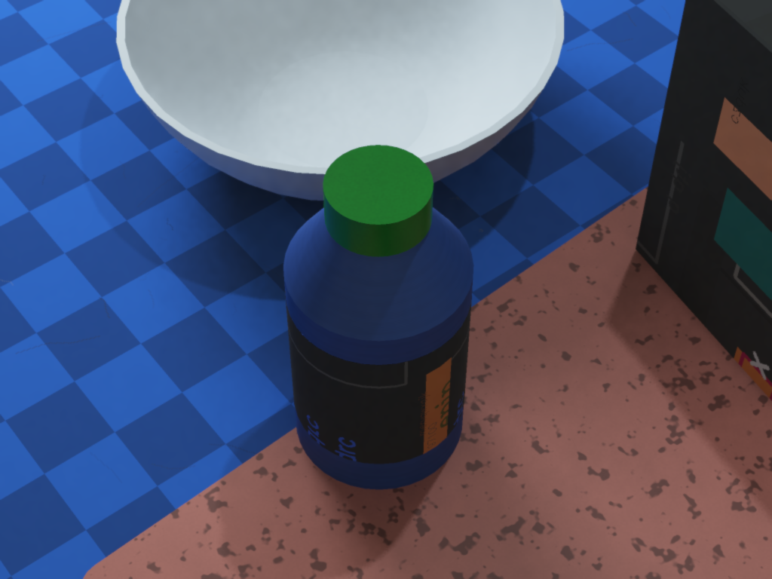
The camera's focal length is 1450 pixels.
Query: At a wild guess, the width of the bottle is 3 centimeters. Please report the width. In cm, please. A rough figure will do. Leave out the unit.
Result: 5
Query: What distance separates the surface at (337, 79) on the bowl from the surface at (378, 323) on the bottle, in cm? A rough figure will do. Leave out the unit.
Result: 20
